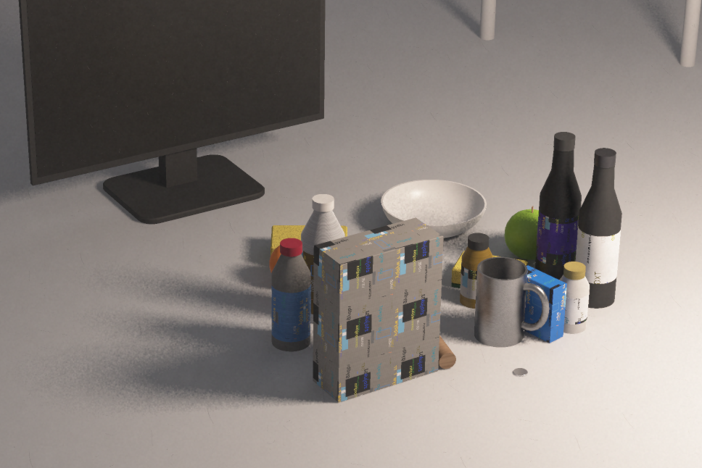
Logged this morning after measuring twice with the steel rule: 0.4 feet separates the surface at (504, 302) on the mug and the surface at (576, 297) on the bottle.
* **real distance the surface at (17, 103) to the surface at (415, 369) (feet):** 4
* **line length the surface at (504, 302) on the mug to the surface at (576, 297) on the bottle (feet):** 0.4
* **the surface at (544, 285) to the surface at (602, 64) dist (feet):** 3.7
